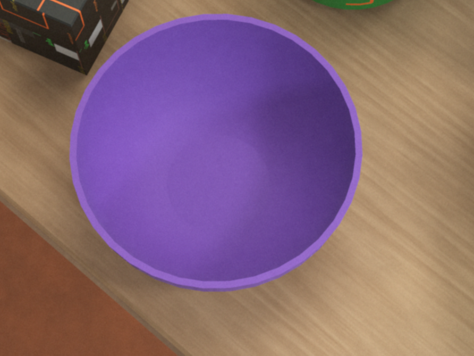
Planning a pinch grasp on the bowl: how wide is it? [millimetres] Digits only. 129
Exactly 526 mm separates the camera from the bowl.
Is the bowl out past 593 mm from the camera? no
